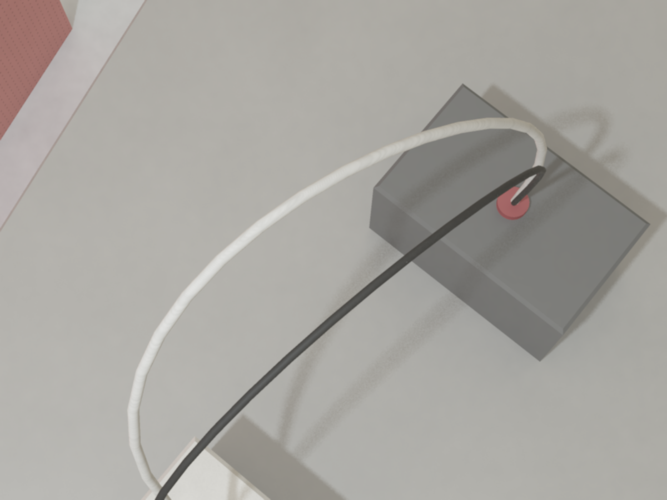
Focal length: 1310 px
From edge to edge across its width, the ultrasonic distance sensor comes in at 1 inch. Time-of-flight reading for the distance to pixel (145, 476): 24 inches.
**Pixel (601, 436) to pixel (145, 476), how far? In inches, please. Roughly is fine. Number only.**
14

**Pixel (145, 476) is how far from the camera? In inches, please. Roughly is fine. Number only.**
24

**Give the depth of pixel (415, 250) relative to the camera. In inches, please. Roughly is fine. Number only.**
20

